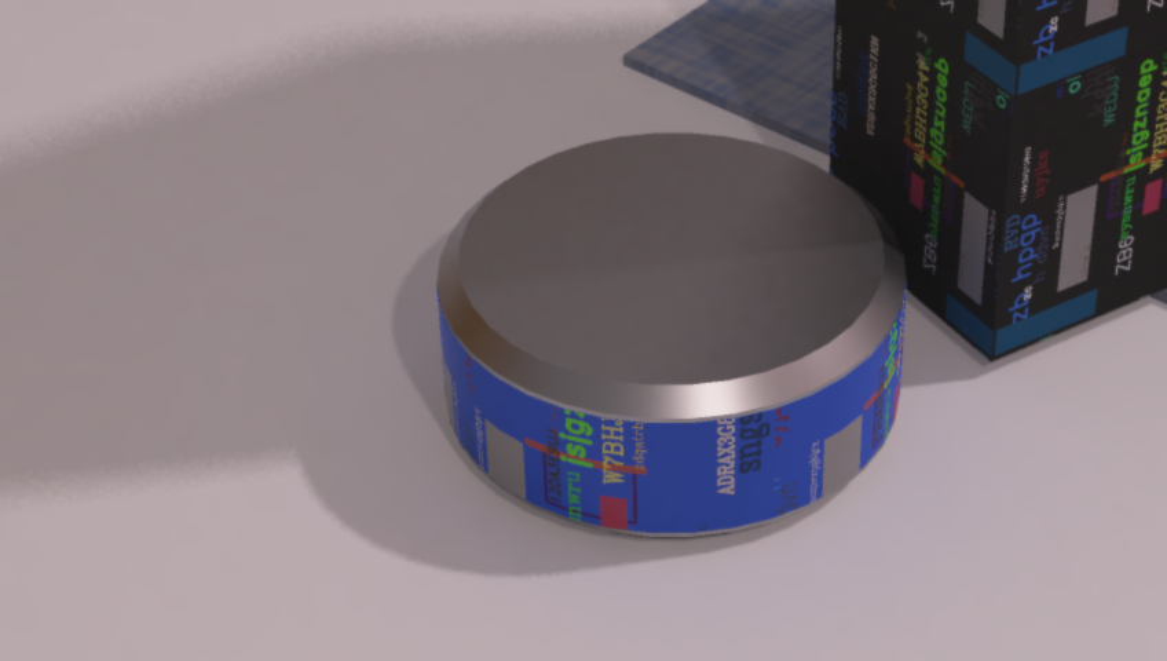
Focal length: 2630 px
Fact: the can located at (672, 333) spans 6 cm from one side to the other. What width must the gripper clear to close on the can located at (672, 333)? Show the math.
Real size ≈ 6.0 cm (given)
Answer: 6.0 cm
